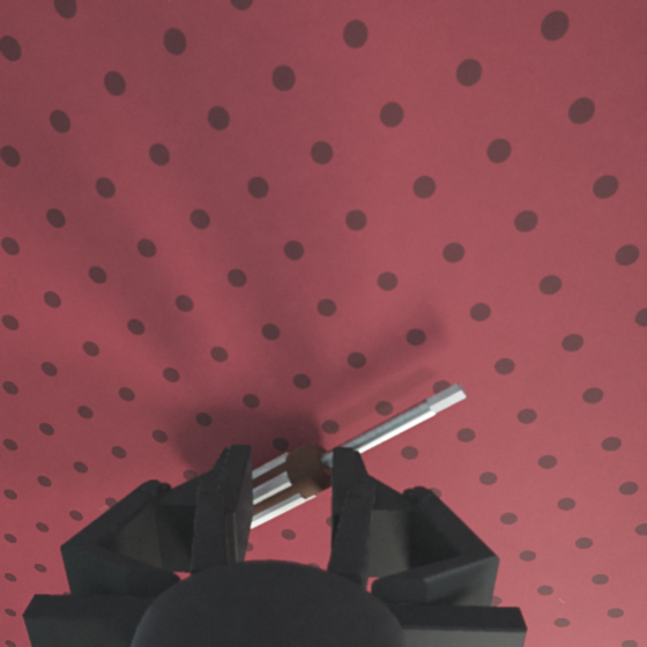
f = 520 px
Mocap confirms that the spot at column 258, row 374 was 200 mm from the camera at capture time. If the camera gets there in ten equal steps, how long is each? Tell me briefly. Going by the figure you gave, it's 20 mm.
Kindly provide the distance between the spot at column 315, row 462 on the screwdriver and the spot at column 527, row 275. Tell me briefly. Straight line: 101 mm.
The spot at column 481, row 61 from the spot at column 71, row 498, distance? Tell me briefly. It comes to 247 mm.
